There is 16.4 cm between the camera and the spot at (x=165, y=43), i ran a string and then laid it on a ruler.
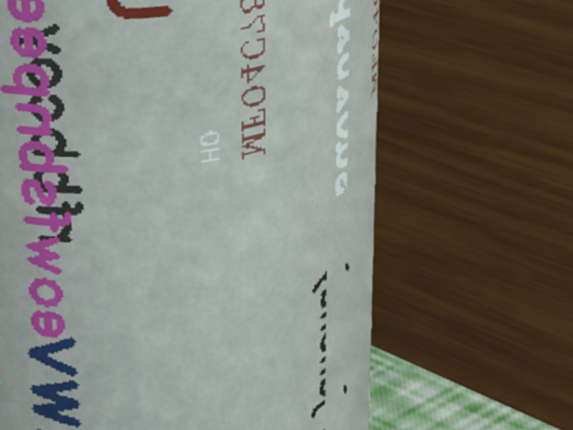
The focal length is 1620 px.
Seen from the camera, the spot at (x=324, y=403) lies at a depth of 19.4 cm.
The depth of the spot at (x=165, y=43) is 16.4 cm.
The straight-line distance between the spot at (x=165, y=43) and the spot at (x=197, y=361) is 3.7 cm.
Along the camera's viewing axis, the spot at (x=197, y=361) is 17.9 cm out.
